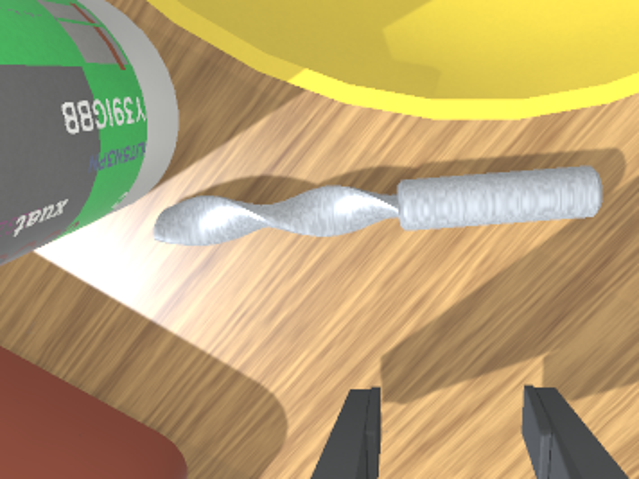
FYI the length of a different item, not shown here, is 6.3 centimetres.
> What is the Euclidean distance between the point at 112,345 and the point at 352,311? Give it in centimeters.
6.3 centimetres
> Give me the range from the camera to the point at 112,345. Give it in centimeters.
14.7 centimetres
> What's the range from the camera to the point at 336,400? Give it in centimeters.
14.2 centimetres
